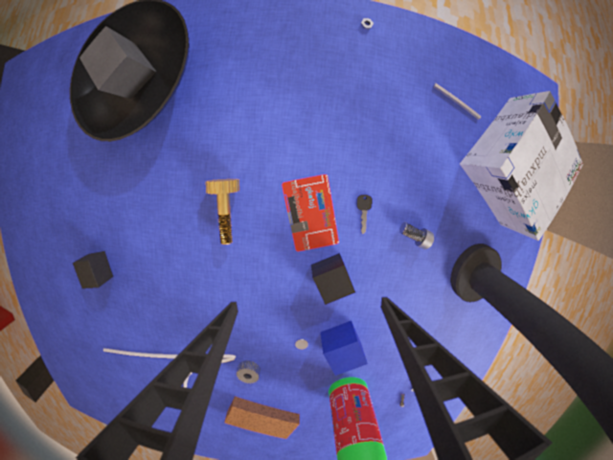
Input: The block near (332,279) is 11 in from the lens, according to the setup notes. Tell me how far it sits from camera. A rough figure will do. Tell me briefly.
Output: That's 11 in.
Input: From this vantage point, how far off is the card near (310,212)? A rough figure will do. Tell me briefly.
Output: 12 in from the camera.
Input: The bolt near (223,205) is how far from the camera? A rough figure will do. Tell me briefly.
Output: The camera is 10 in from the bolt near (223,205).
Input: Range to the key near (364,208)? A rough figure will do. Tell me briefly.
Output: That's 12 in.
